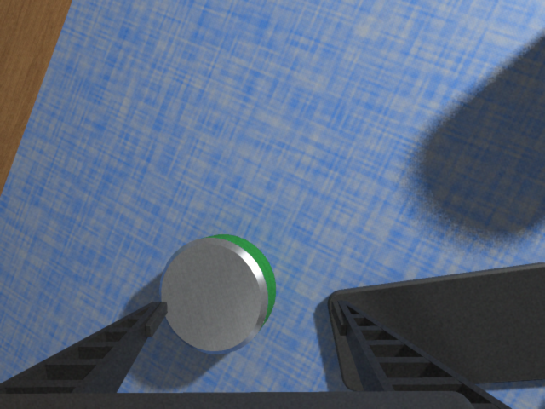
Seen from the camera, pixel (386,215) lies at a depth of 24.5 centimetres.
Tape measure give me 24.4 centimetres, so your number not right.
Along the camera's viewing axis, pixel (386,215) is 24.4 centimetres out.
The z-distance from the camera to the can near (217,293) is 23.7 centimetres.
